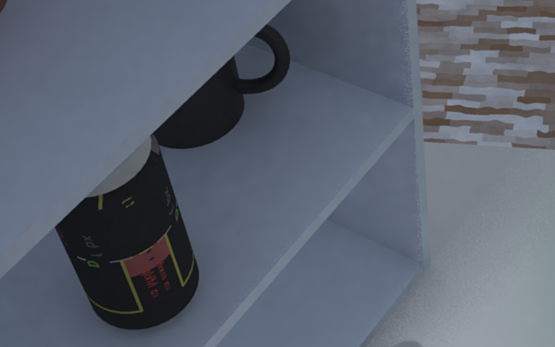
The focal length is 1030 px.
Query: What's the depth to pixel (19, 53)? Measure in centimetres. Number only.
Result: 48.9
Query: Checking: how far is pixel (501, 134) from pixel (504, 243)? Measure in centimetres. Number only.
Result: 138.5
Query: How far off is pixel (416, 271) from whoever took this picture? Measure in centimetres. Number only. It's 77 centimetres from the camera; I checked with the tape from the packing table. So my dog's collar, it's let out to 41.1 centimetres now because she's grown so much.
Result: 77
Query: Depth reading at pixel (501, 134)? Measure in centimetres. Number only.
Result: 212.9
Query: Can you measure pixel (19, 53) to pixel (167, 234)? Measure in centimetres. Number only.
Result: 11.8
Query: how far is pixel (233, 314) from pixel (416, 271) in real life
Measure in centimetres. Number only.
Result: 23.9
